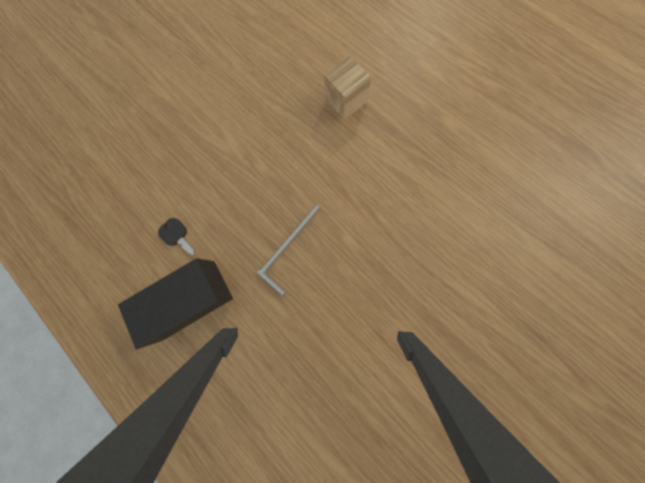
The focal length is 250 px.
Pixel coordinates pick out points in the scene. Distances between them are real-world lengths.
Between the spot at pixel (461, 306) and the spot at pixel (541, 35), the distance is 273 mm.
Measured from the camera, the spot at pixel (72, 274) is 231 mm away.
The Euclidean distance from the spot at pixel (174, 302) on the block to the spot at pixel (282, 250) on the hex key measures 92 mm.
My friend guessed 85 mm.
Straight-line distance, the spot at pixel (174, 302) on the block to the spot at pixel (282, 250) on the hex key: 92 mm.
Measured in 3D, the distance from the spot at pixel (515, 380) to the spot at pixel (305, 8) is 401 mm.
